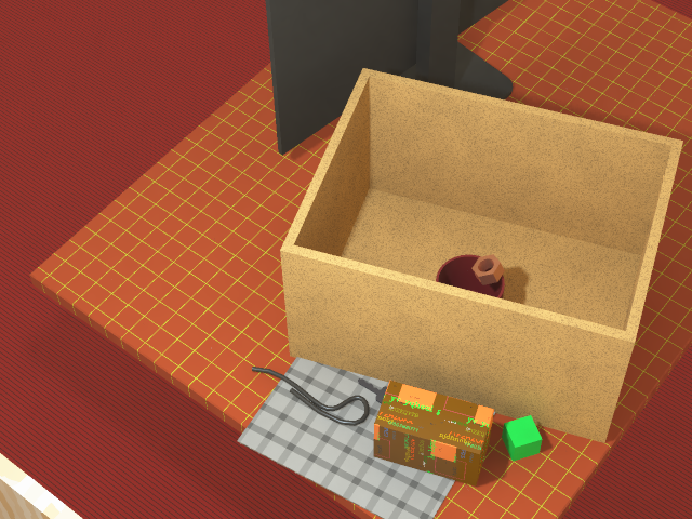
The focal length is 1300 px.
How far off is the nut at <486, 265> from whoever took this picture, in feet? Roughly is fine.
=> Roughly 5ft from the viewpoint.
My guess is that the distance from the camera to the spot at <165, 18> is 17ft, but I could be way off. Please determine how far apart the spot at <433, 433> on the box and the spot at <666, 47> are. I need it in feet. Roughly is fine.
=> Somewhere around 3ft.
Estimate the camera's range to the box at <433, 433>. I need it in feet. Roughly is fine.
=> 5ft from the camera.
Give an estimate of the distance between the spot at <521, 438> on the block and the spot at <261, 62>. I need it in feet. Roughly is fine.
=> Around 6ft, point to point.
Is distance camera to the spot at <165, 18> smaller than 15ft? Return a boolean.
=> True
